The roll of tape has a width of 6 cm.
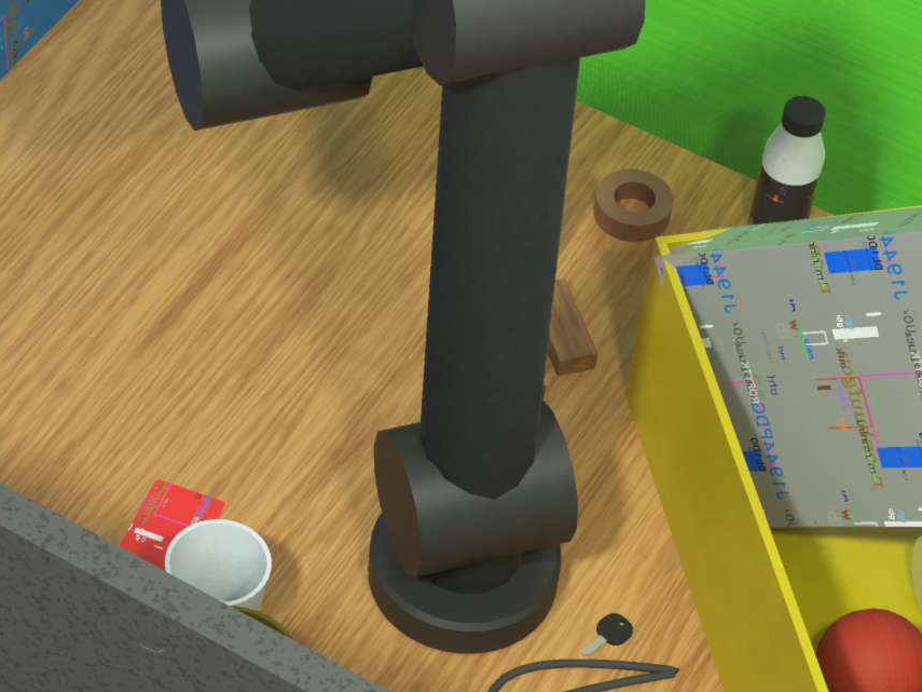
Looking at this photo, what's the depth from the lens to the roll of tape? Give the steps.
True size ≈ 6.0 cm (given)
Edges: (594, 205), (672, 205)
Apparent size = 672 − 594 = 78 px
Focal length ≈ 2760 px
Distance from the camera = focal length × true size / apparent size = 2760 × 6.0 / 78 = 212.3 cm
